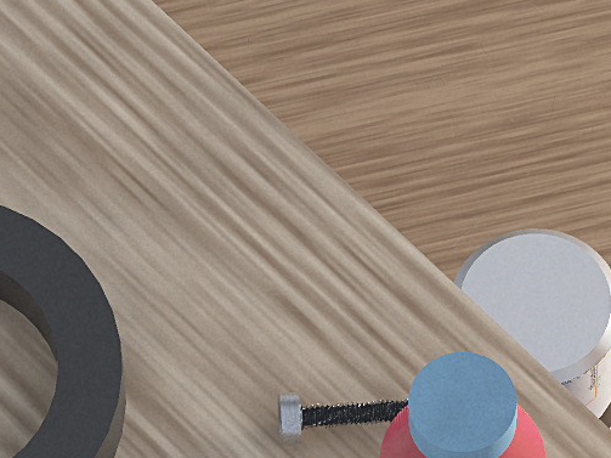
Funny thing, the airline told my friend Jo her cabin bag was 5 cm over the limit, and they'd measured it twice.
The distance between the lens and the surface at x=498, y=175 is 330 cm.
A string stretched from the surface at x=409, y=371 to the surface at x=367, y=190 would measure 137 cm.
